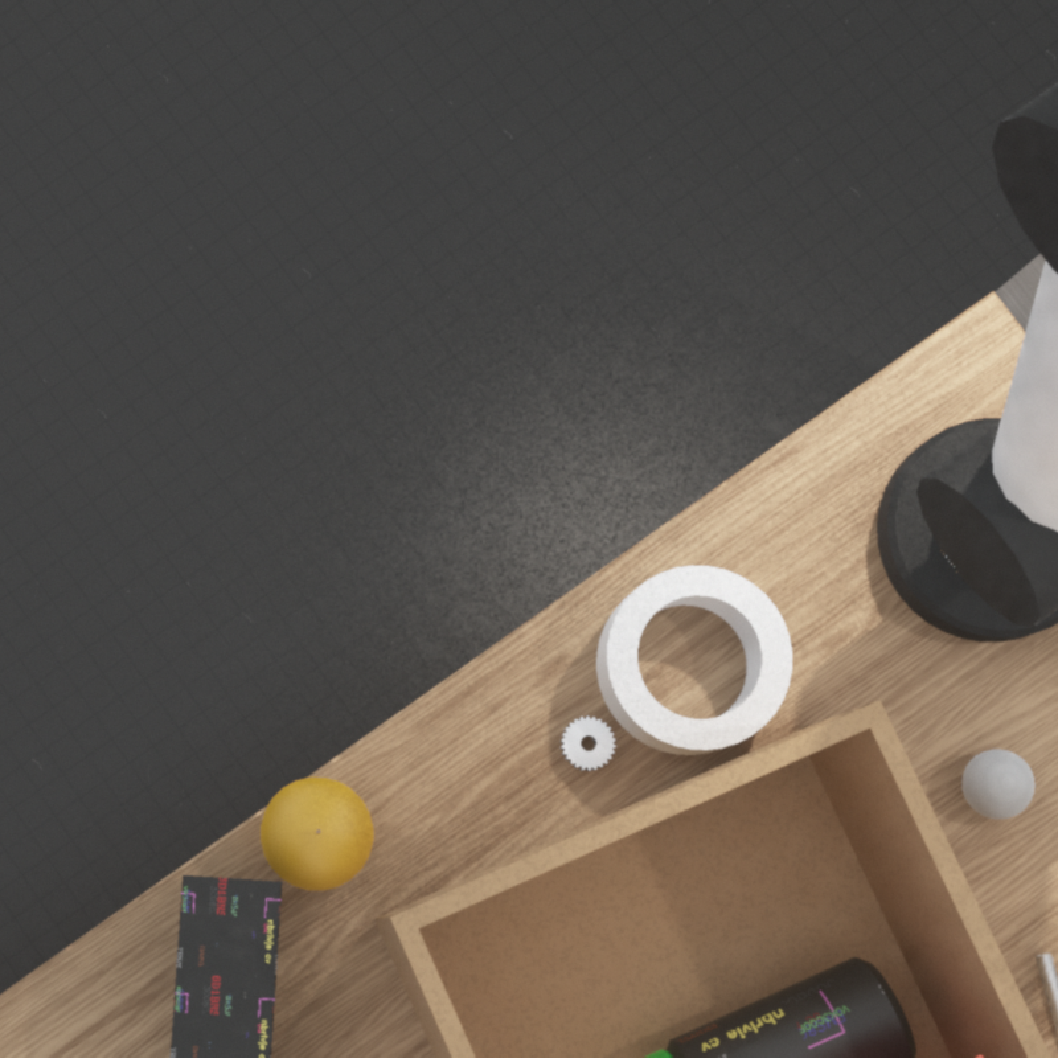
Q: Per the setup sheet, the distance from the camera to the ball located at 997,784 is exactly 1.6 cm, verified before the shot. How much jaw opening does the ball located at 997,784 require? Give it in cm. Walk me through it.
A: 1.6 cm can't be right, so I'll go by the picture.
Depth ≈ 156.1 cm
Edges: (962, 784), (1033, 784)
Size in the image = 1033 − 962 = 71 px
Focal length ≈ 2570 px
Real size = depth × size in the image ÷ focal length = 156.1 × 71 ÷ 2570 = 4.3 cm
